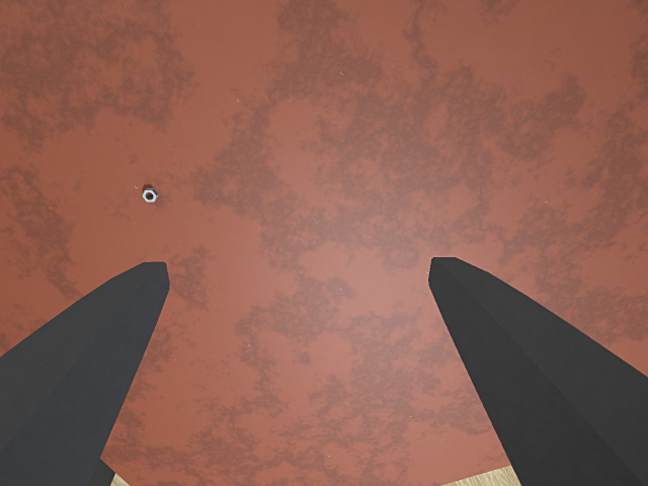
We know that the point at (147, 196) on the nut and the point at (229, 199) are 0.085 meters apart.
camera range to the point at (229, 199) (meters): 0.397
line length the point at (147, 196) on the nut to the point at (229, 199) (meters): 0.085
